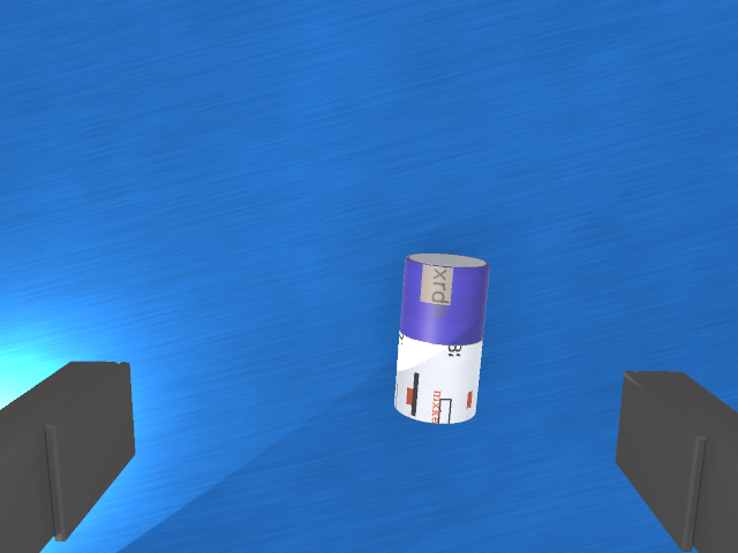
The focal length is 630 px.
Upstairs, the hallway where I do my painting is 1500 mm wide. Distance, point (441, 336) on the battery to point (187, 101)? roughly 135 mm
